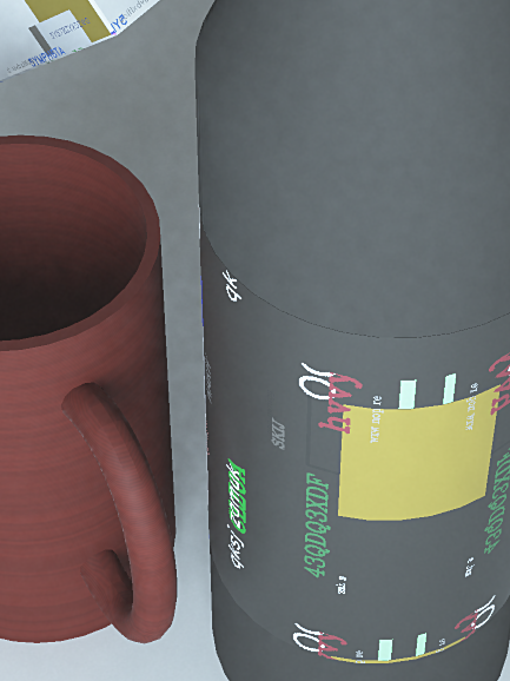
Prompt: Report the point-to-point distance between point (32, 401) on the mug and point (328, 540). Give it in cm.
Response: 7.1

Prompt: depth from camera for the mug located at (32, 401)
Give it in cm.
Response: 41.2

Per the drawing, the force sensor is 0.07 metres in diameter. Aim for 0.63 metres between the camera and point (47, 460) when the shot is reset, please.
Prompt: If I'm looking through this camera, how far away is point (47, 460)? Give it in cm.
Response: 42.8

